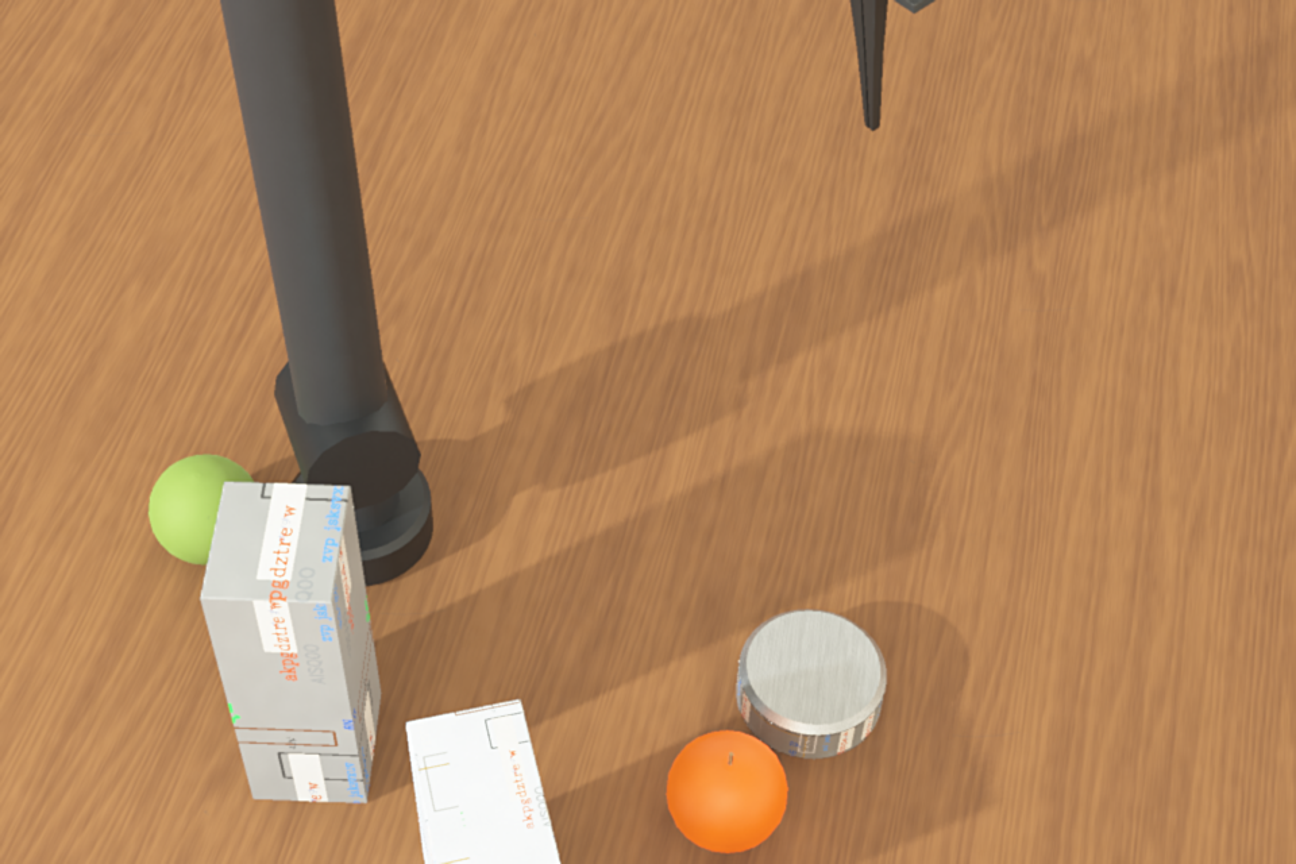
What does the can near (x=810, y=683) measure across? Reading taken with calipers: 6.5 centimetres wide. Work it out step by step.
Real size = 6.5 cm (given)
Answer: 6.5 cm
